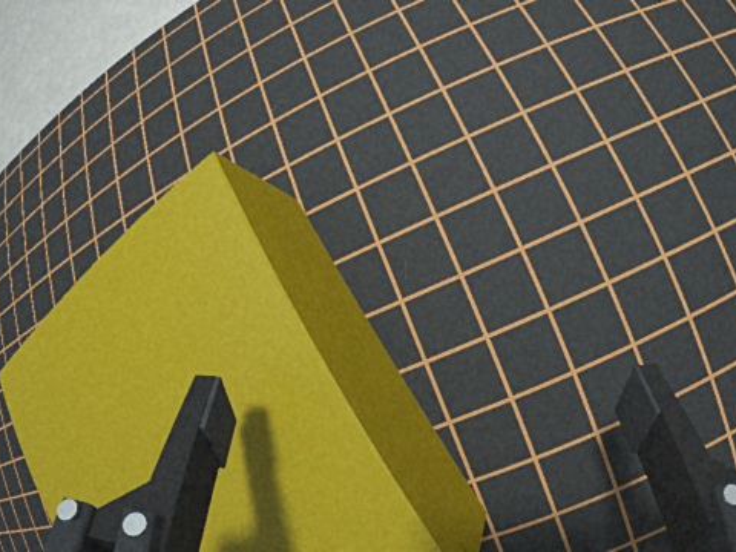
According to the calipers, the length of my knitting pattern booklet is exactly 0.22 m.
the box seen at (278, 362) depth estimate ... 0.12 m
